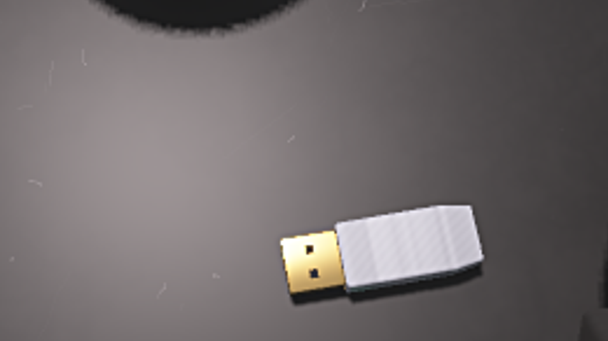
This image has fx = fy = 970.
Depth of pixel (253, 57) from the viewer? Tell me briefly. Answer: It's roughly 8.9 in from the lens.
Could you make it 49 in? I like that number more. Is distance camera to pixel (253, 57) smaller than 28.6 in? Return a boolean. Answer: True
